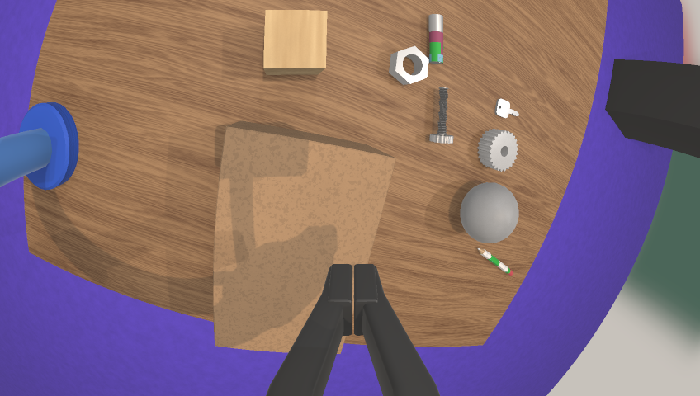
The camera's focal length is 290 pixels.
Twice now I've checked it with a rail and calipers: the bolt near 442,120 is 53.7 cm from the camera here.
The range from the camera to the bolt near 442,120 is 53.7 cm.
